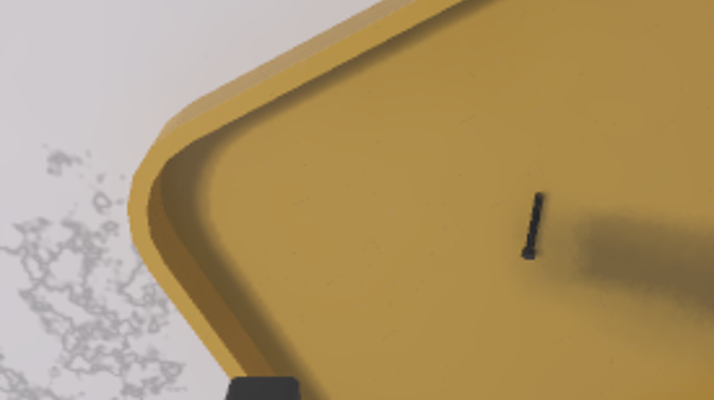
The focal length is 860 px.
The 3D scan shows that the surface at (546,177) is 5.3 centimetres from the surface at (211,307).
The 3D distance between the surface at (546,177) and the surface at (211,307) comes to 5.3 centimetres.
